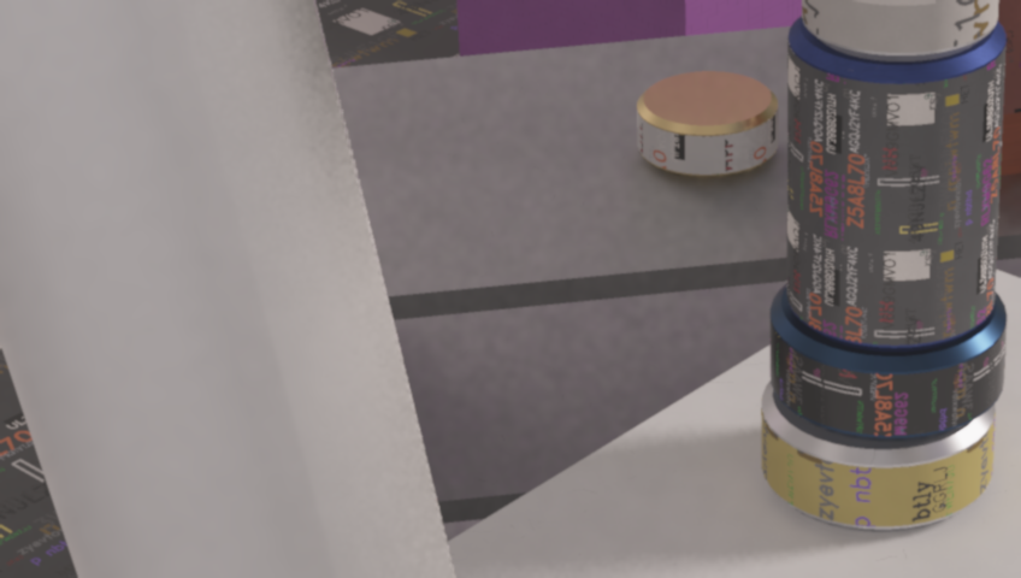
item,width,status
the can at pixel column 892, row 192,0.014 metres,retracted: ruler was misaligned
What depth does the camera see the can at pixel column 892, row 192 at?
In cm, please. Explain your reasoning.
Actual size ≈ 7.2 cm
Edges: (788, 182), (998, 187)
Size in pixels = sqrt((998 - 788)^2 + (187 - 182)^2) = 210 px
Focal length ≈ 2870 px
Distance = focal length * actual size / size in pixels = 2870 * 7.2 / 210 = 98.4 cm
